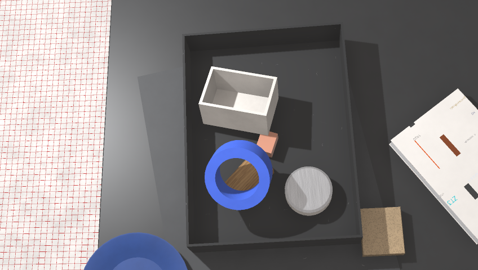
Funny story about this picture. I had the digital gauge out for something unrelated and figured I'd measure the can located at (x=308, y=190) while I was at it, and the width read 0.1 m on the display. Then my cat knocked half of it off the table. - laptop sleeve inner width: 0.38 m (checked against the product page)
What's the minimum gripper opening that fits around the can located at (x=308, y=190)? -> 0.1 m
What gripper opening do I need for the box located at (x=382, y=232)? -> 0.08 m
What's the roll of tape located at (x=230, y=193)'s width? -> 0.13 m
